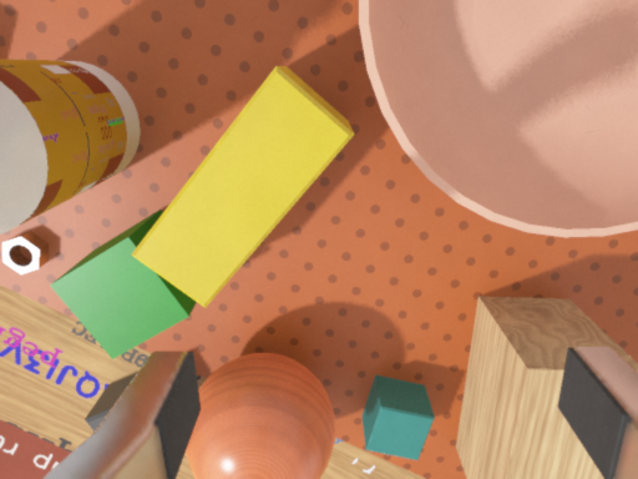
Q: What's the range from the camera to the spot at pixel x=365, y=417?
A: 24.8 centimeters.
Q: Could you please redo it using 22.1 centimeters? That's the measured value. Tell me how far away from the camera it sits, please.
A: 22.1 centimeters.
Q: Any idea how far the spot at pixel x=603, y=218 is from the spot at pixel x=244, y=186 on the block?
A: 11.5 centimeters.
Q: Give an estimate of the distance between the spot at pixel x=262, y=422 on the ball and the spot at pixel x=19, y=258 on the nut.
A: 12.2 centimeters.
